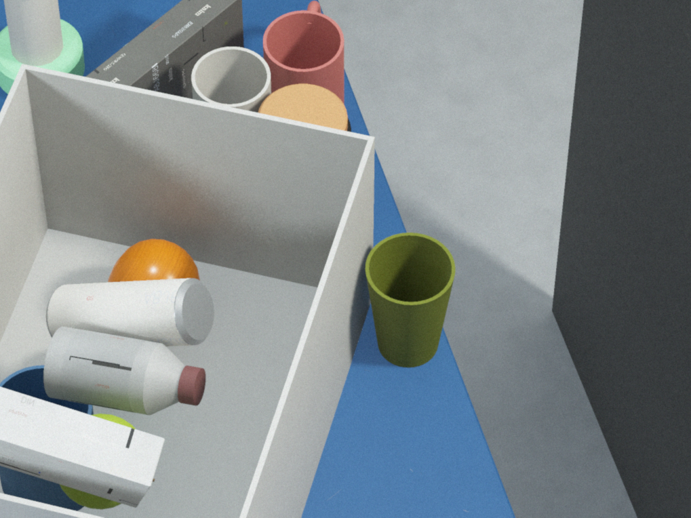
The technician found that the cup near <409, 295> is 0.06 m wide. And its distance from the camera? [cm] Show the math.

True span ≈ 6.0 cm (as stated)
Edge pixels: (372, 306), (450, 293)
Span in pixels = sqrt((450 - 372)^2 + (306 - 293)^2) = 79 px
Focal length ≈ 2750 px
Depth = focal length * true span / span in pixels = 2750 * 6.0 / 79 = 208.9 cm
